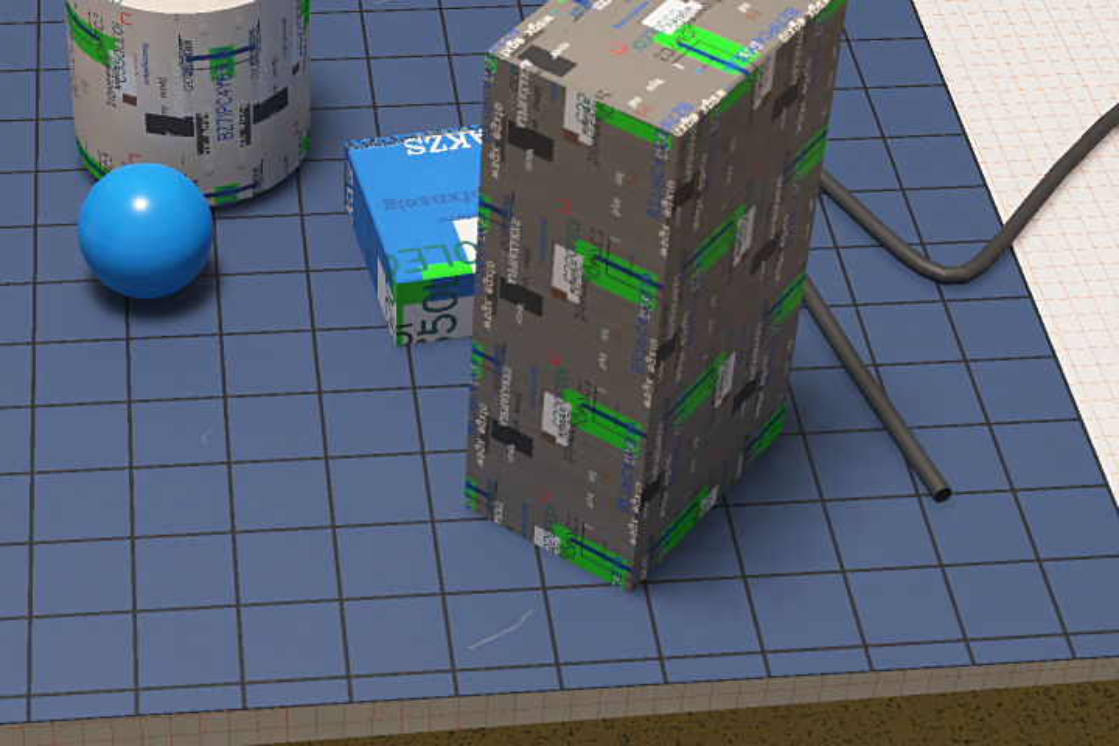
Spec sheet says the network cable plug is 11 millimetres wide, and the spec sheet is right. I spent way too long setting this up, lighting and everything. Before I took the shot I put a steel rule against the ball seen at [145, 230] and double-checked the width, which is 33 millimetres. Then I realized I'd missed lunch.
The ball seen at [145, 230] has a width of 33 millimetres.
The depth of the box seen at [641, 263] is 553 millimetres.
